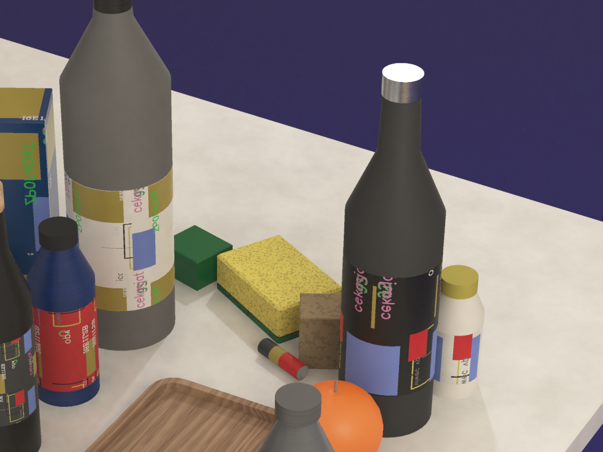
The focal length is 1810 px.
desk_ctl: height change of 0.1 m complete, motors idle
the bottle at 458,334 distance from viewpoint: 1.44 m
